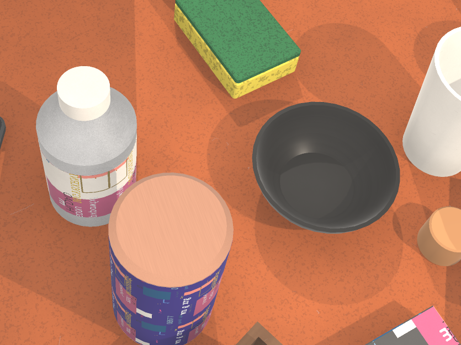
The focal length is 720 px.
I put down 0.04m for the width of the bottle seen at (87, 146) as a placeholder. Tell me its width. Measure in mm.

Approximately 59 millimetres

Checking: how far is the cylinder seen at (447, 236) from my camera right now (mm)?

Approximately 501 millimetres

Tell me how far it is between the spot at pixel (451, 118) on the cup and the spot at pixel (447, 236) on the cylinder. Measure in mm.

Approximately 82 millimetres

